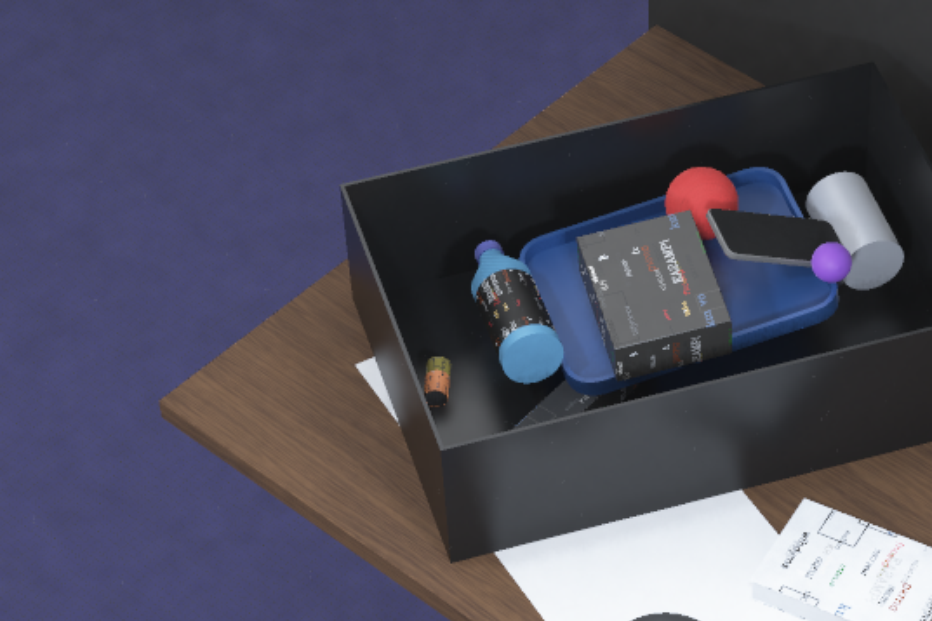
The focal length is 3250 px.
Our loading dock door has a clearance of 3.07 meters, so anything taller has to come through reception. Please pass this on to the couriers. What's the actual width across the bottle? The width of the bottle is 0.07 meters.
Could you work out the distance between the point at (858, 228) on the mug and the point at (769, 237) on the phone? The direct distance between the point at (858, 228) on the mug and the point at (769, 237) on the phone works out to 0.11 meters.
